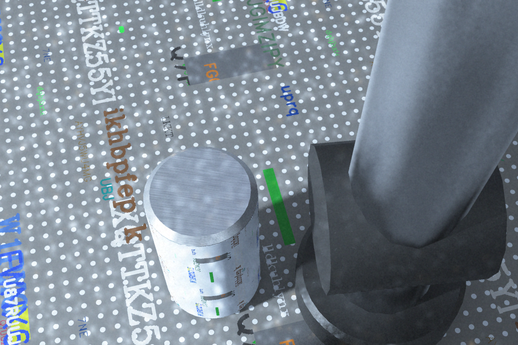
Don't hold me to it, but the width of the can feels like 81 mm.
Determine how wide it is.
63 mm.

